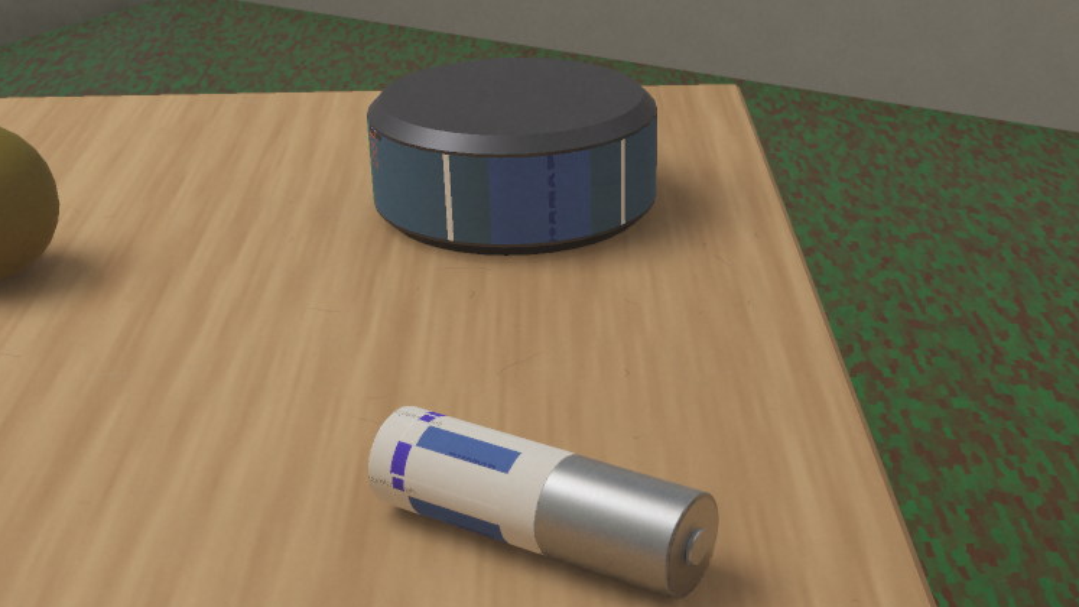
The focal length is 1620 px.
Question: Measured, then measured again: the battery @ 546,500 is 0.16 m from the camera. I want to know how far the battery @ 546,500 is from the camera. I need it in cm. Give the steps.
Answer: Depth = 16.0 cm (your figure)
So the depth is 16.0 cm.
